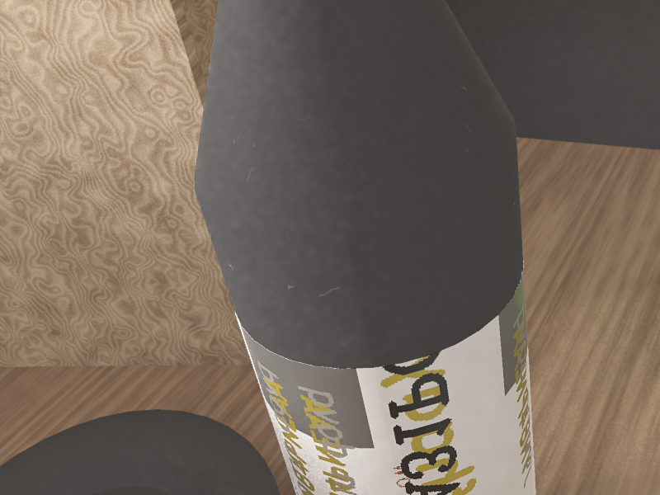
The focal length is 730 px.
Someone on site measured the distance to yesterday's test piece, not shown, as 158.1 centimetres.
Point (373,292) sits 14.9 centimetres from the camera.
